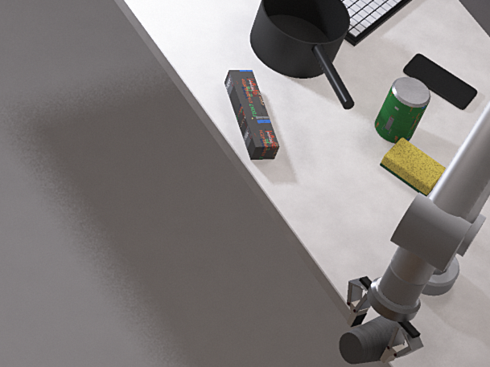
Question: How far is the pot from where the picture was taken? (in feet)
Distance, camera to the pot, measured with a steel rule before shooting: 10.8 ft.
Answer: 10.8

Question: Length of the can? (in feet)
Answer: 0.4

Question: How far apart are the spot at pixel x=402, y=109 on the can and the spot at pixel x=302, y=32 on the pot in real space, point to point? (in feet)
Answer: 1

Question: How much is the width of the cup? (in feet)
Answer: 0.2

